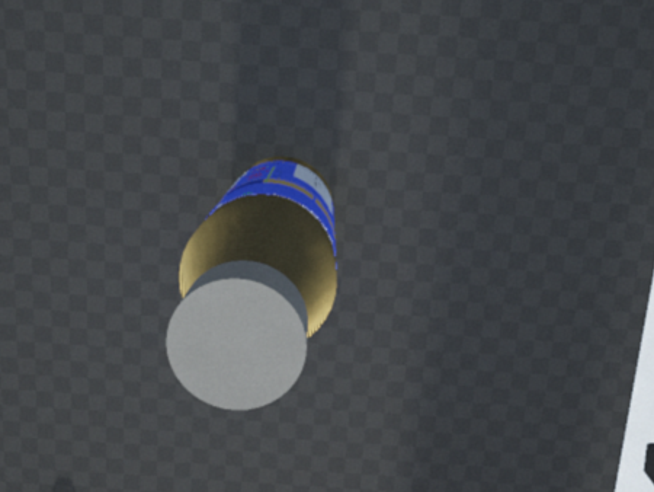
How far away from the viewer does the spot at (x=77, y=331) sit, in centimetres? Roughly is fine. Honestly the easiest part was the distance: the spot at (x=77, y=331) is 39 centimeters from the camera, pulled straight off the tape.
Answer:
39 centimeters.
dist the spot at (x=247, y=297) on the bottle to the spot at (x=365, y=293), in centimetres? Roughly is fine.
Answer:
Approximately 21 centimeters.
